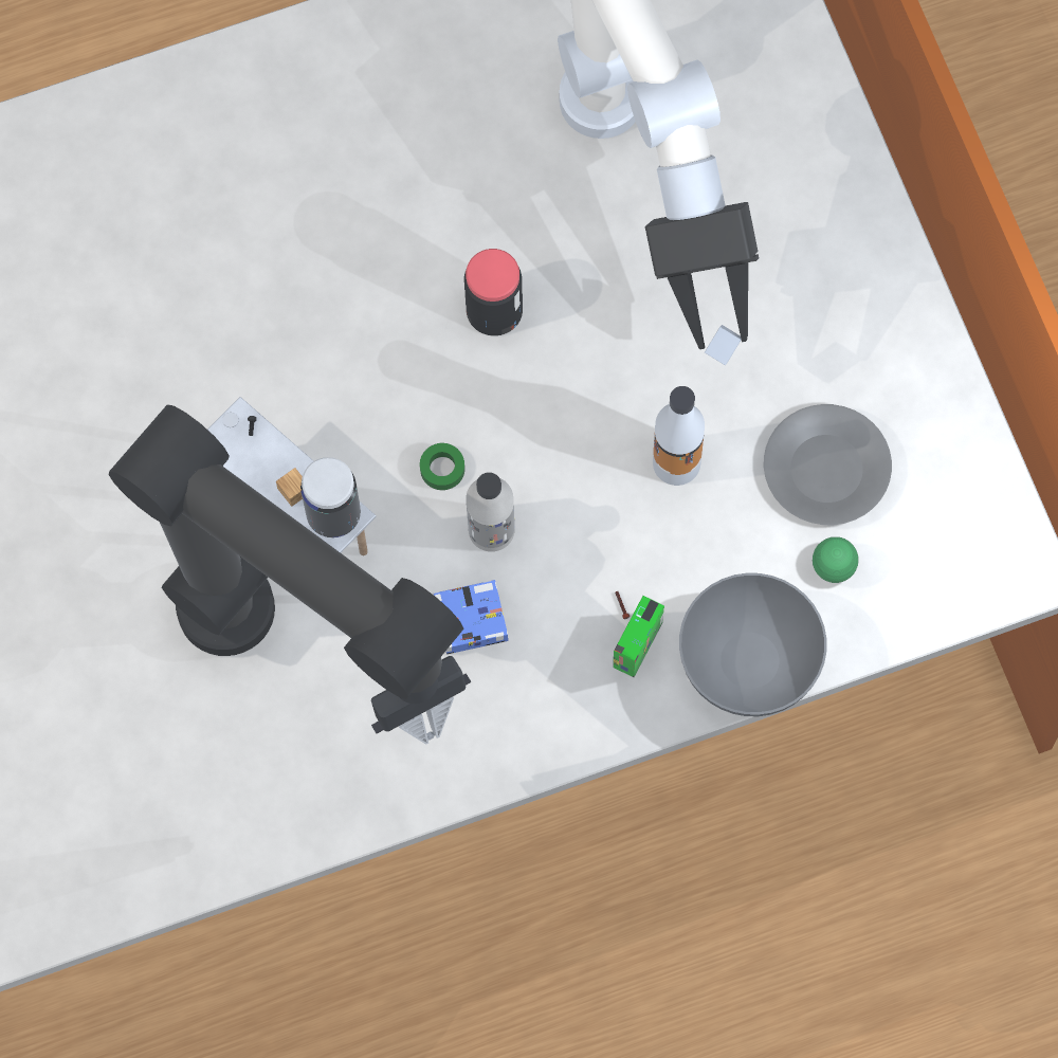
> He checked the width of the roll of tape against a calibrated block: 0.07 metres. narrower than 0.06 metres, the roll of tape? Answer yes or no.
No.
